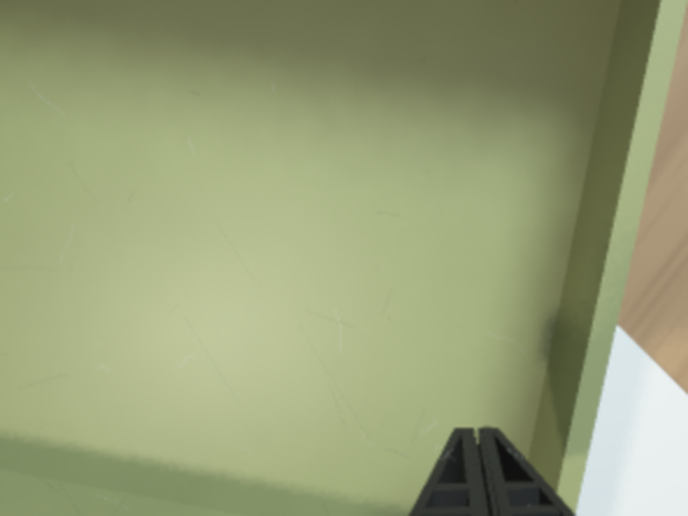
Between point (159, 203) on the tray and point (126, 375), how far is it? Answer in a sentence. My estimate is 5.7 cm.
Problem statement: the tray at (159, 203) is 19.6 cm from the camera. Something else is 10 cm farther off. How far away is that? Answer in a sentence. That would be 29.6 cm.
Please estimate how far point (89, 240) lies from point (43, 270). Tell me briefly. Straight line: 1.9 cm.
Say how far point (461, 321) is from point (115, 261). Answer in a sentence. I get 11 cm.
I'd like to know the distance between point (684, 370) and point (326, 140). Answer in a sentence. I get 13.2 cm.
